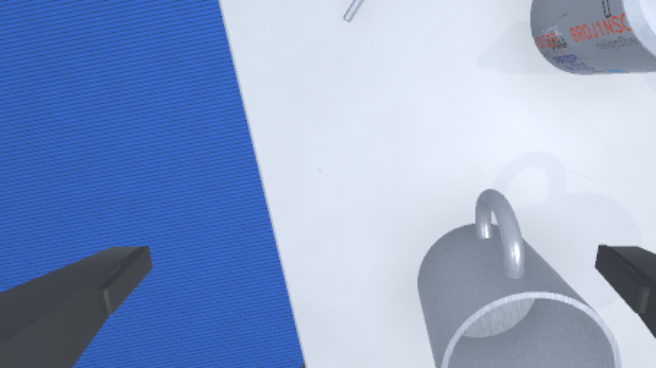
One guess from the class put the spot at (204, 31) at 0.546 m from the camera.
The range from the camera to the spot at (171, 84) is 1.088 m.
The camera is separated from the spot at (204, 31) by 1.051 m.
